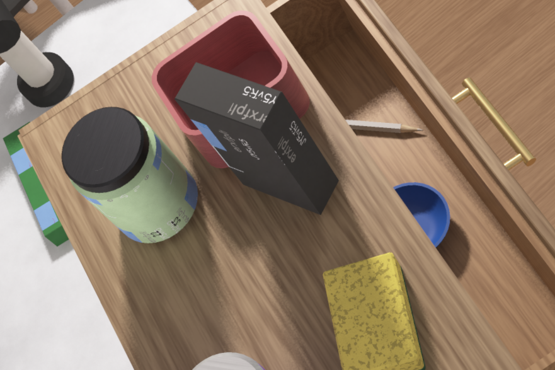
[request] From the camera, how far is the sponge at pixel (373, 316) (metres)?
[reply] 0.99 metres.
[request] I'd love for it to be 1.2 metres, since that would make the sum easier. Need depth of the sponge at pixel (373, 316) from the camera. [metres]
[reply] 0.99 metres.
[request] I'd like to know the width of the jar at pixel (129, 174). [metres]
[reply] 0.079 metres.
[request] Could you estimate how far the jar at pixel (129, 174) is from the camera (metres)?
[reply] 1.019 metres.
